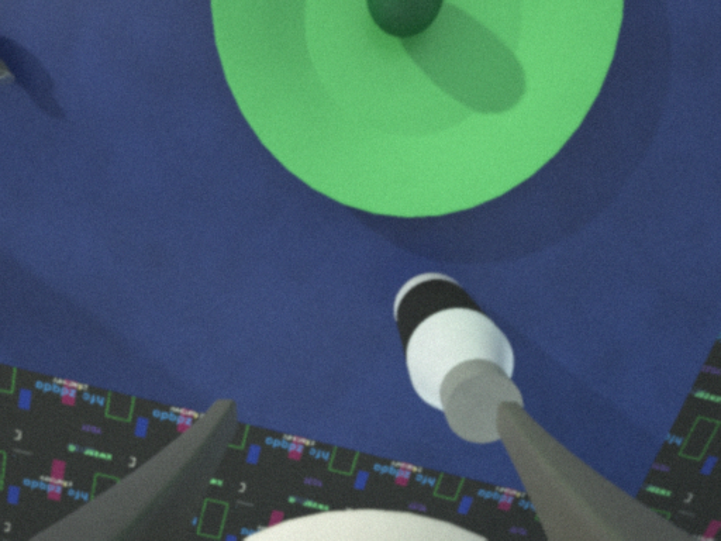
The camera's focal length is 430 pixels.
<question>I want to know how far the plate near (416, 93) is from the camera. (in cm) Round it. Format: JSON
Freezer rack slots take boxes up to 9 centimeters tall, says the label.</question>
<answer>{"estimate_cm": 25}</answer>
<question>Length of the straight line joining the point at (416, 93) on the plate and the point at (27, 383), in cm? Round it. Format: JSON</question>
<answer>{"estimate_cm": 121}</answer>
